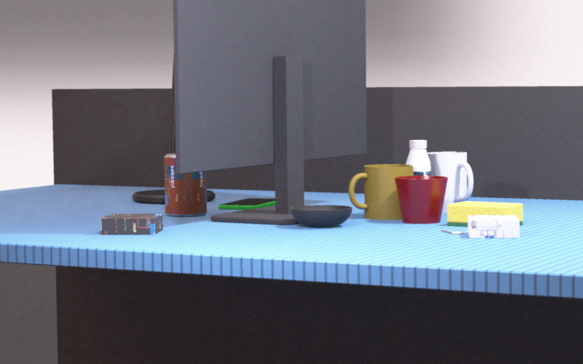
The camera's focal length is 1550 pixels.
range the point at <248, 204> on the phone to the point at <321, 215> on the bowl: 1.4 feet
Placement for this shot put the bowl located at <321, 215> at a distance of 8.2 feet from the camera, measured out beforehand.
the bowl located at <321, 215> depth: 8.2 feet
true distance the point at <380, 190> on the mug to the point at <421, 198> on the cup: 0.4 feet
